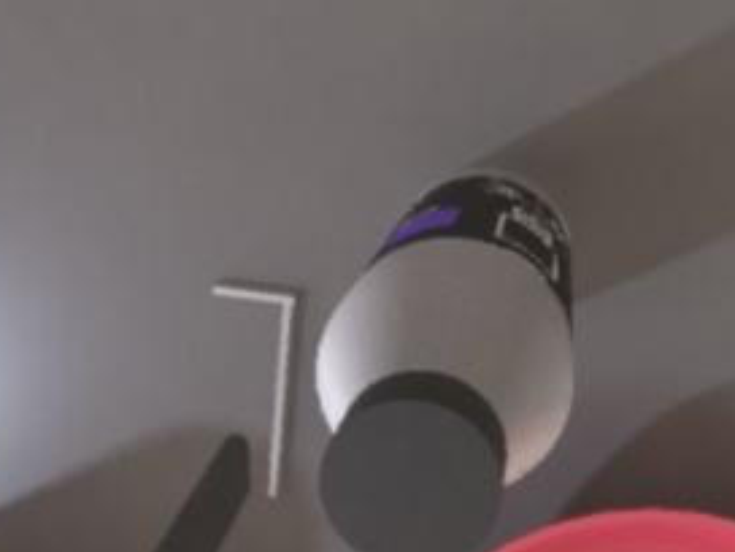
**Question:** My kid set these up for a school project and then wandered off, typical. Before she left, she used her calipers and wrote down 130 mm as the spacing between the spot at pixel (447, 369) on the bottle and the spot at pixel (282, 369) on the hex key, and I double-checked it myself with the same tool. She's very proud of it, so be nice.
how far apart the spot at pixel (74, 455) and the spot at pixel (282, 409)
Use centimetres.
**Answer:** 6.2 centimetres

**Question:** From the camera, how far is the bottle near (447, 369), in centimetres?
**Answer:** 15 centimetres

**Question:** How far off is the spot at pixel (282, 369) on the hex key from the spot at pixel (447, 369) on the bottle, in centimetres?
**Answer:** 13 centimetres

